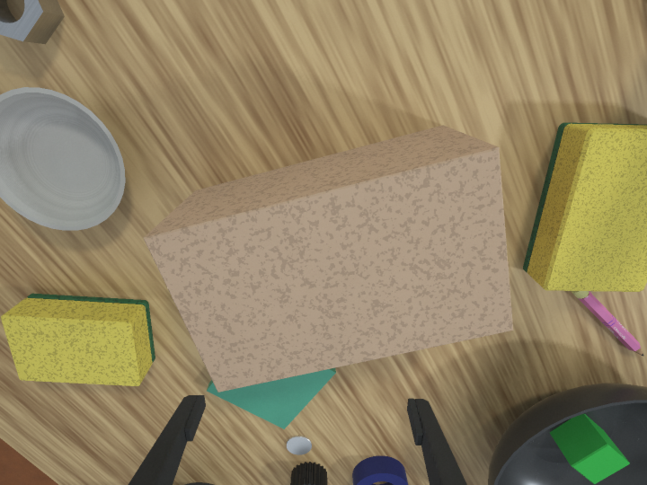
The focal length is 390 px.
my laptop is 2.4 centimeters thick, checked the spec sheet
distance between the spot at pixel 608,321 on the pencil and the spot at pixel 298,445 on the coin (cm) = 30.2
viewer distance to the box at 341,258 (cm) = 20.4
